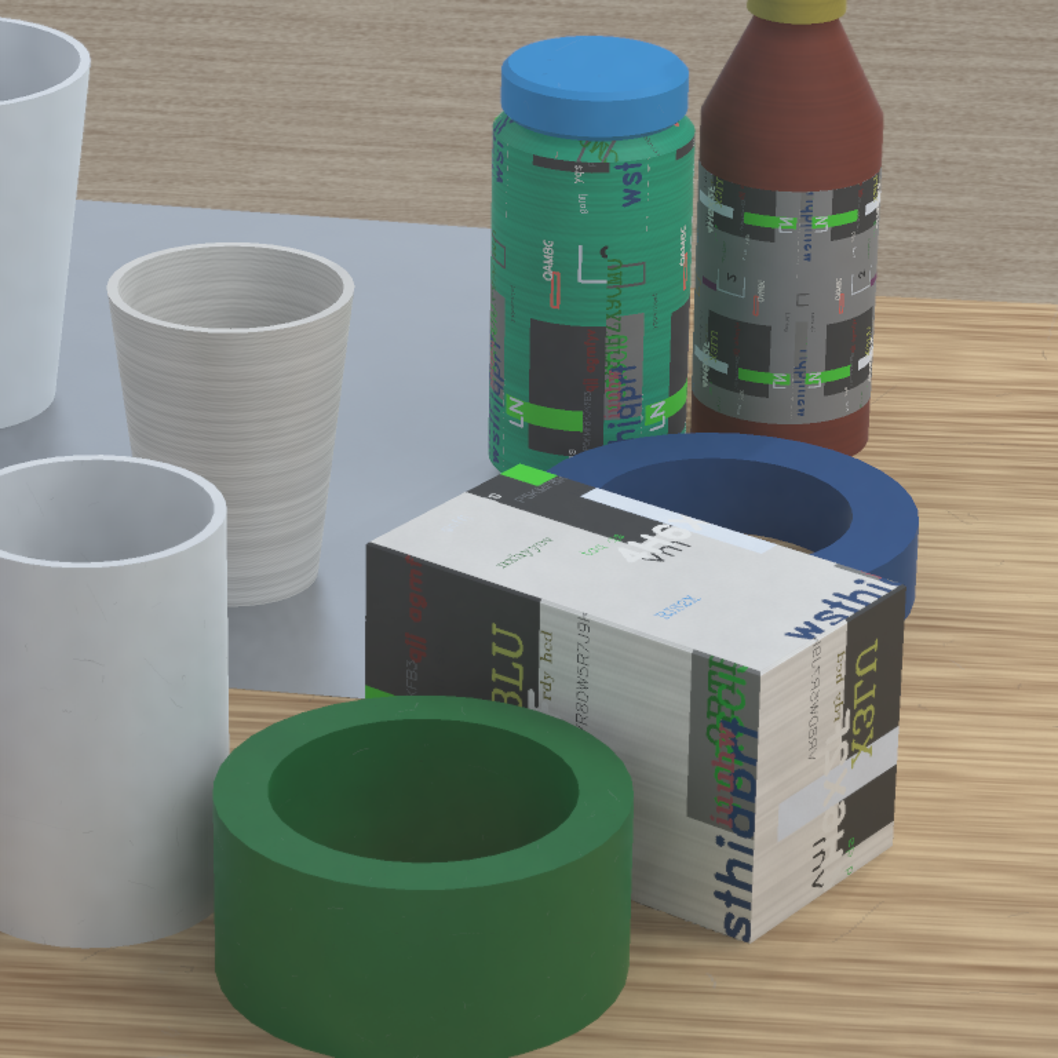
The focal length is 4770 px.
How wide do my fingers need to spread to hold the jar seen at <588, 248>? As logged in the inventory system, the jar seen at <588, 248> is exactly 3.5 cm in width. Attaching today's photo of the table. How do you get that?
Physical size = 3.5 cm (given)
So the width is 3.5 cm.
